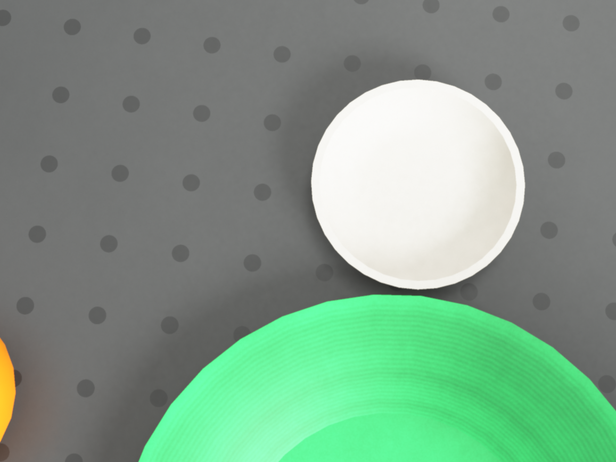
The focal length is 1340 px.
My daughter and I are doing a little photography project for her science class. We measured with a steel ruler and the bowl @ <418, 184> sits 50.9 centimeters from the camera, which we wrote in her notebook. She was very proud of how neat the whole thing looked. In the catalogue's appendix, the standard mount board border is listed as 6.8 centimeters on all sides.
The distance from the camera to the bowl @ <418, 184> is 50.9 centimeters.
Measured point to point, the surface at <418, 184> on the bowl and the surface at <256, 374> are 9.5 centimeters apart.
